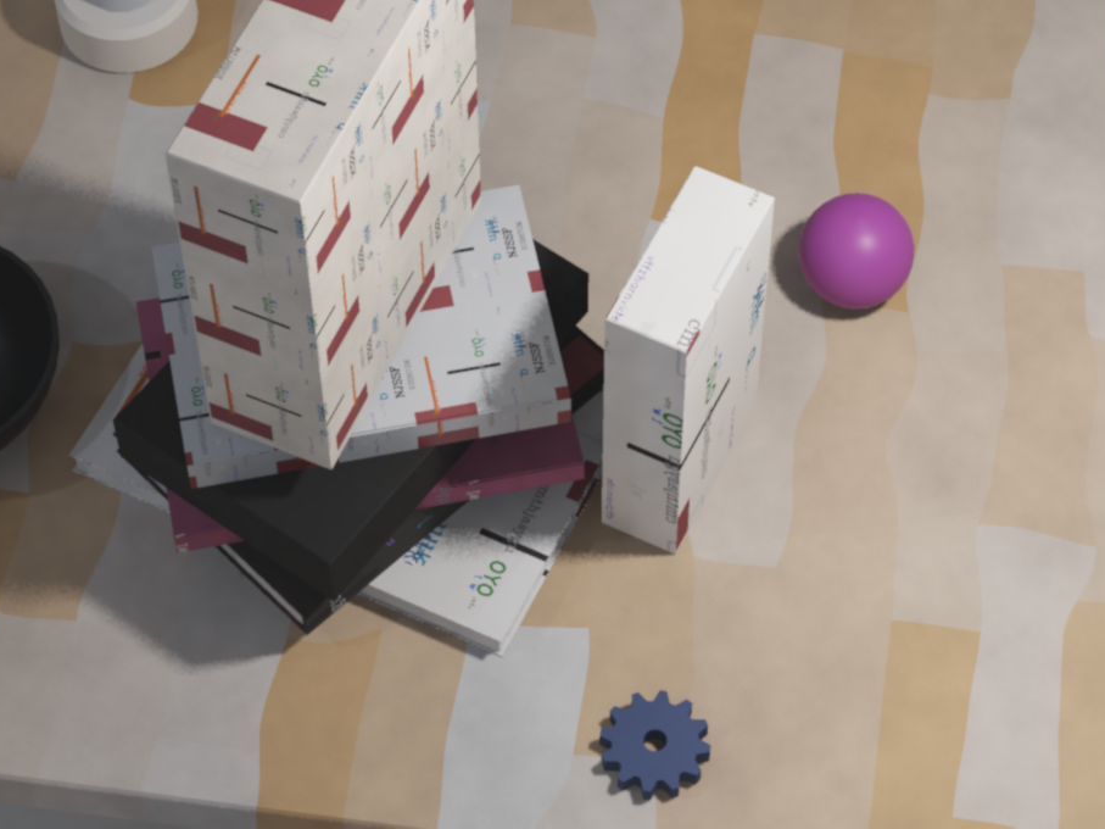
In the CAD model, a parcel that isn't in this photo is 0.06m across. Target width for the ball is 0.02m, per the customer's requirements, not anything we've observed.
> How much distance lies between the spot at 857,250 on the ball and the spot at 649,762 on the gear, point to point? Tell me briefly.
That's roughly 0.27m.
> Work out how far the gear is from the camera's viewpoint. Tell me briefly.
It's roughly 1.49m from the lens.
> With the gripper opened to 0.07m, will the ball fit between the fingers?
Yep.
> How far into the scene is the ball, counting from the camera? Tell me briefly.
The depth is 1.6m.
